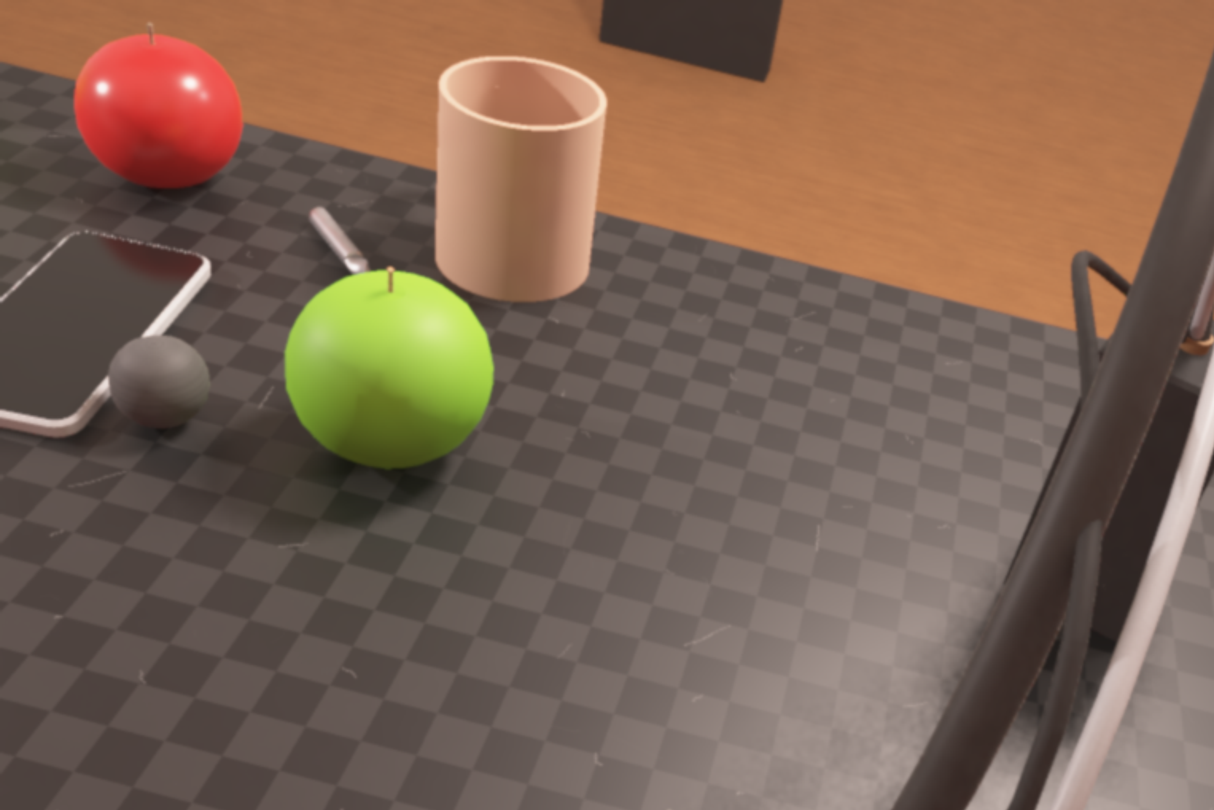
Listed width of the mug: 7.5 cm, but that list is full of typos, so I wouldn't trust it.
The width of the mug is 7.7 cm.
